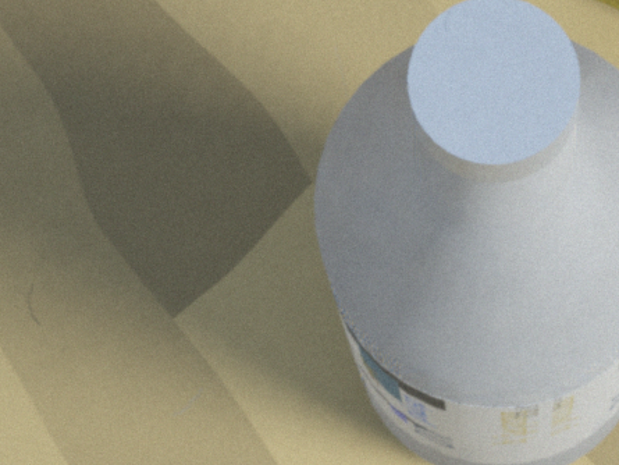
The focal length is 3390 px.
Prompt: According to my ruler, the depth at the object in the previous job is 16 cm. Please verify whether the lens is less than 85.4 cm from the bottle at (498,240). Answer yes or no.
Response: yes

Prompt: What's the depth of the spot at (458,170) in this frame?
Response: I'd estimate 59.9 cm.

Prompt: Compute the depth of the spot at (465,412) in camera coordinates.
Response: Its depth is about 74.3 cm.

